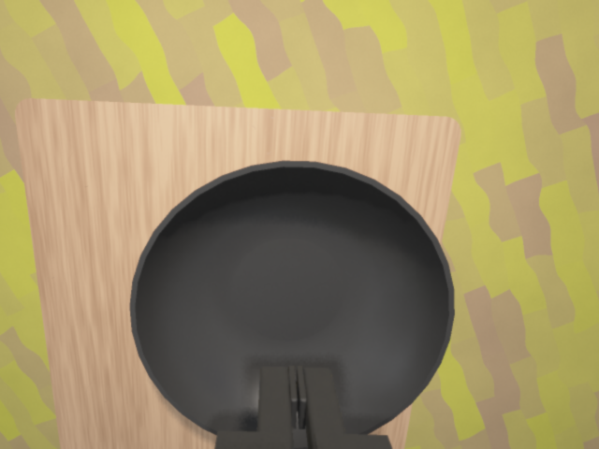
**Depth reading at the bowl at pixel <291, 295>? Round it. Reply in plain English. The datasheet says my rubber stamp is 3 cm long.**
I'd estimate 24 cm.

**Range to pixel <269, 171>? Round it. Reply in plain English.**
I'd say 18 cm.

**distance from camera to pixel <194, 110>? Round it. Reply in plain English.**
It's about 21 cm away.

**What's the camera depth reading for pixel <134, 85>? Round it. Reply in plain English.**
It's about 20 cm away.

